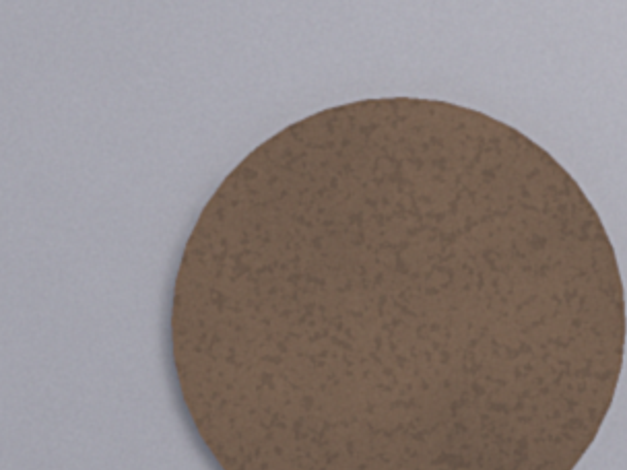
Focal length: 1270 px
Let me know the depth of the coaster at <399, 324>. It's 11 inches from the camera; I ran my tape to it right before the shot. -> 11 inches.
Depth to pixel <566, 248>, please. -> 10.9 inches.
